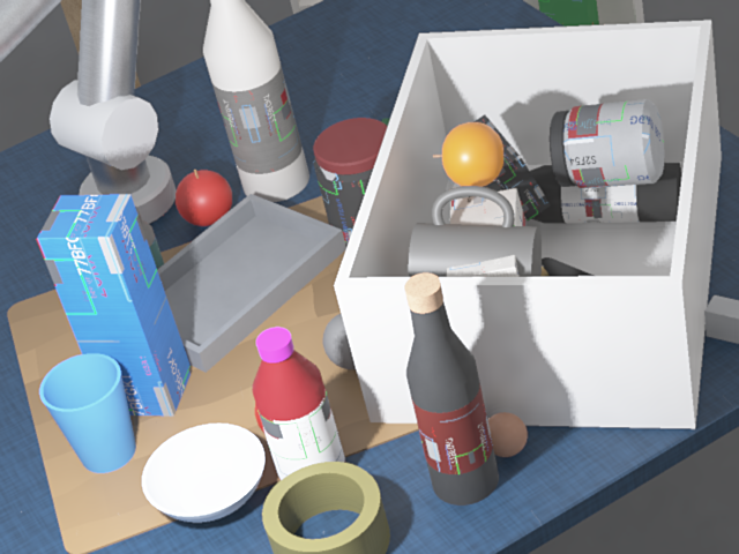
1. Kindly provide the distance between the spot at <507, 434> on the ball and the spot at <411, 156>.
1.1 feet
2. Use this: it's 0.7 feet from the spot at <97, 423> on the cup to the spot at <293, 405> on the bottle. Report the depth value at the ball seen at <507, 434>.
5 feet
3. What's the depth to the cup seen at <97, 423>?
5.2 feet
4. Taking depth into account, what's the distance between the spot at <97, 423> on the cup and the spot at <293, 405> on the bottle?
0.7 feet
